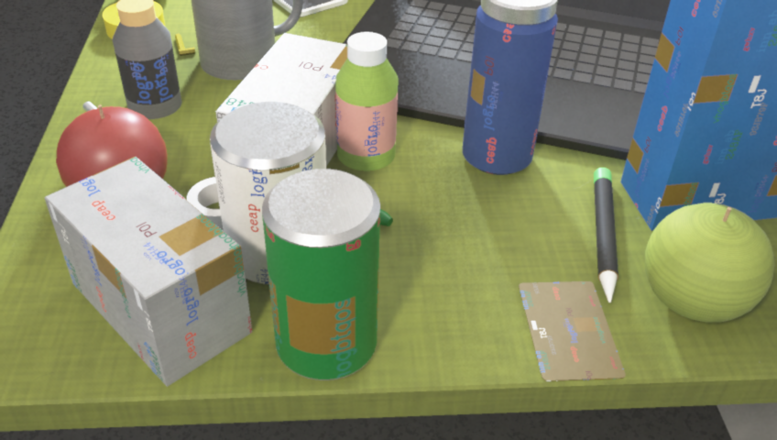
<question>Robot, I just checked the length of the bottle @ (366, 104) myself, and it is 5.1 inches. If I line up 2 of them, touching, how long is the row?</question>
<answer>10.2 inches</answer>
